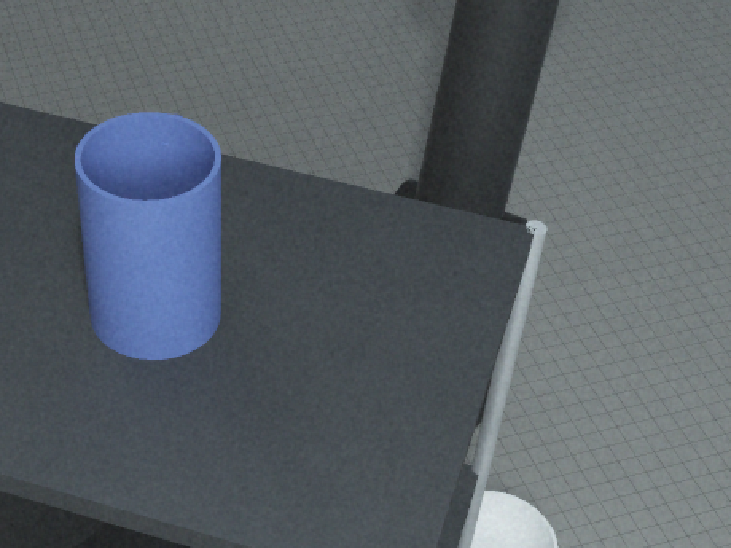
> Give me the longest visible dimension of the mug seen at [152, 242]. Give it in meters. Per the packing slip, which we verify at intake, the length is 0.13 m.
0.13
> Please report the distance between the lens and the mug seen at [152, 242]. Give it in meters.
0.675
